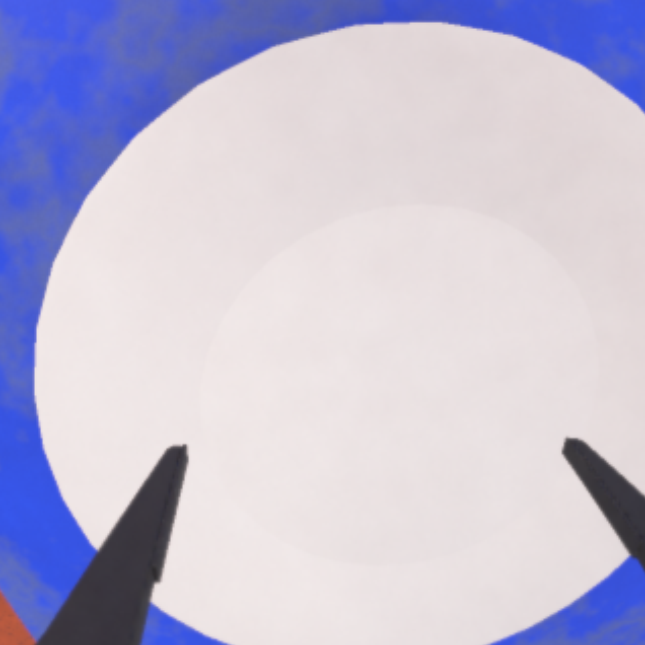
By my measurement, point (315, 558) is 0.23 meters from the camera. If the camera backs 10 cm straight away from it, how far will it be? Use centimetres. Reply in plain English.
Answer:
Going by the figure you gave, it's 33 cm.
